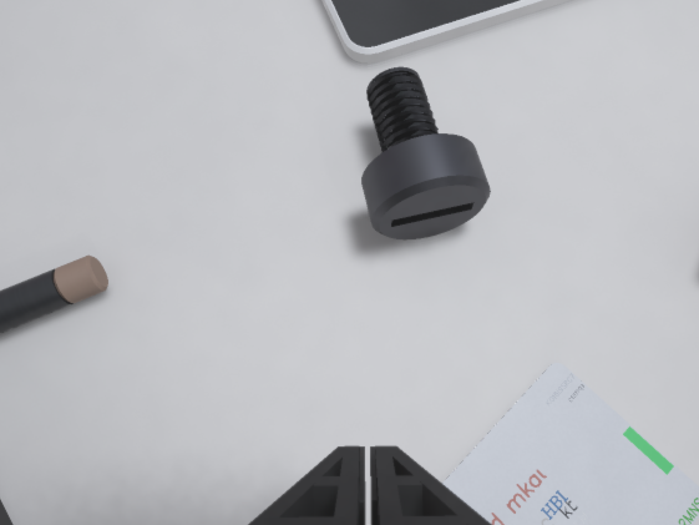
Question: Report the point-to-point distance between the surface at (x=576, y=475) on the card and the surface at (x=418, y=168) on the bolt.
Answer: 9.8 cm.

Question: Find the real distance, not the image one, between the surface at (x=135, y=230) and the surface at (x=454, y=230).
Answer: 11.3 cm.

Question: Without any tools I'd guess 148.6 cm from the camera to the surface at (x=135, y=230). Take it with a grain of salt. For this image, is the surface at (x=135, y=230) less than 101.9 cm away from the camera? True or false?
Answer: True.

